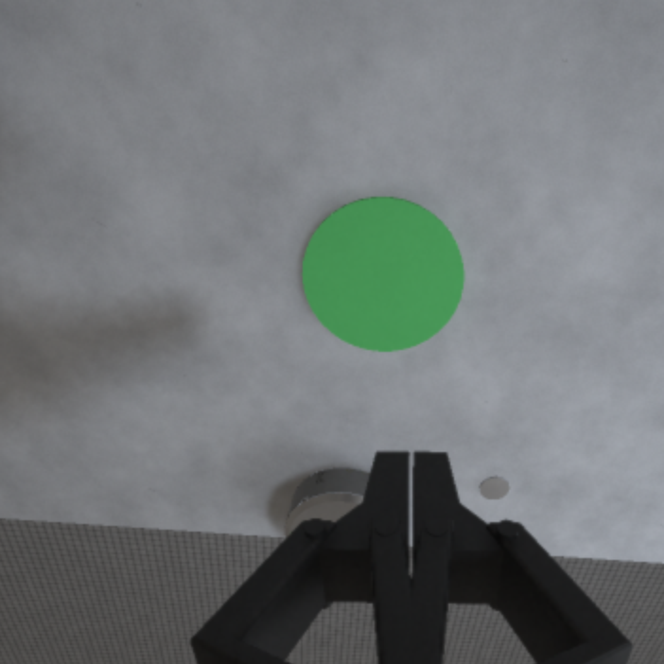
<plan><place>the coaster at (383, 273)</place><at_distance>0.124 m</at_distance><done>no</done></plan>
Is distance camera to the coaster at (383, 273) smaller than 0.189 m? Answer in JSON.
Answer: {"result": false}
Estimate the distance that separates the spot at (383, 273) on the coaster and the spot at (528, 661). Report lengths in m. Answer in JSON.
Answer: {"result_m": 2.229}
